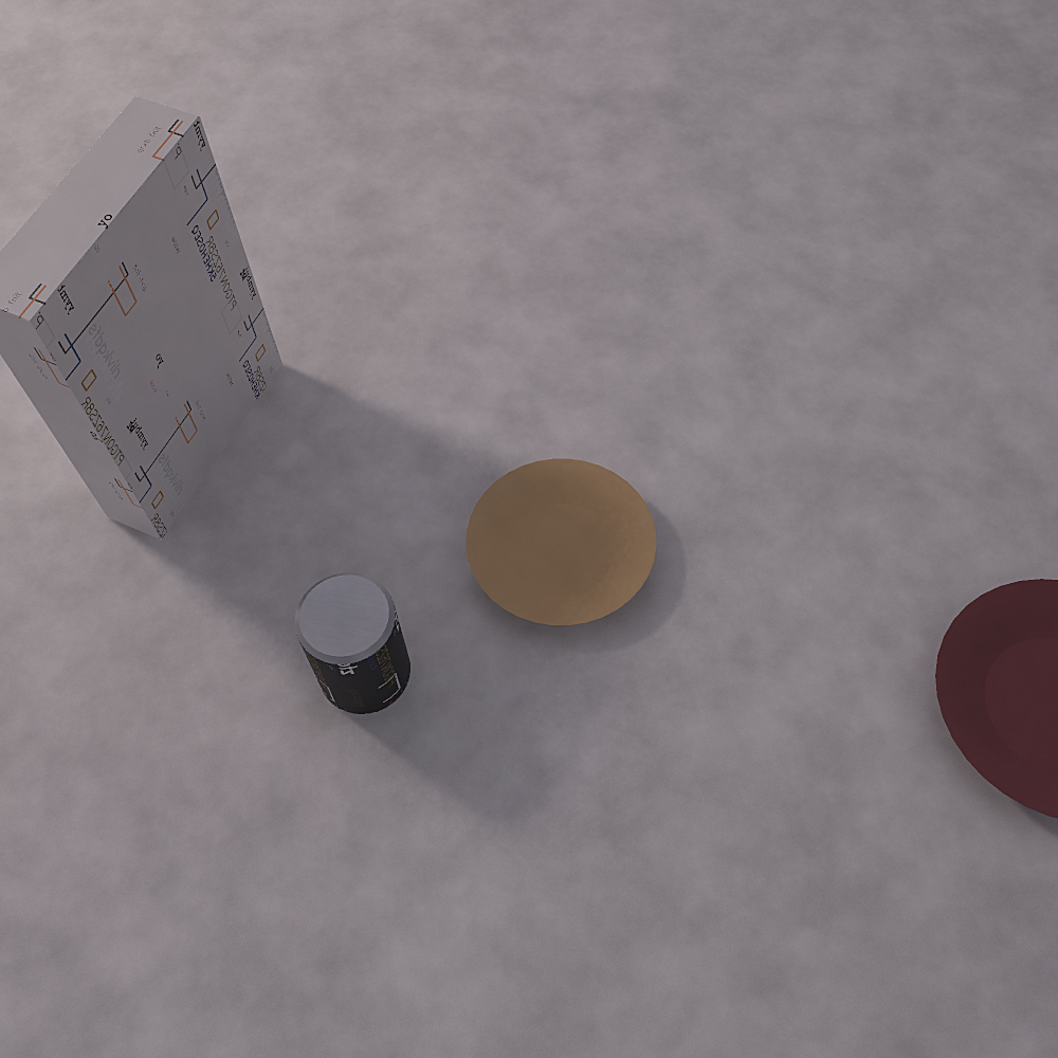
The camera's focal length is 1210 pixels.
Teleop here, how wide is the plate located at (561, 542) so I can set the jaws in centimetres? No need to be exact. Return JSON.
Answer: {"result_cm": 16}
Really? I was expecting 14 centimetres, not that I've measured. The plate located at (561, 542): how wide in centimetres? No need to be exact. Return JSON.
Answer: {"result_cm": 16}
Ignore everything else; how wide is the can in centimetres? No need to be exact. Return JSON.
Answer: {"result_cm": 7}
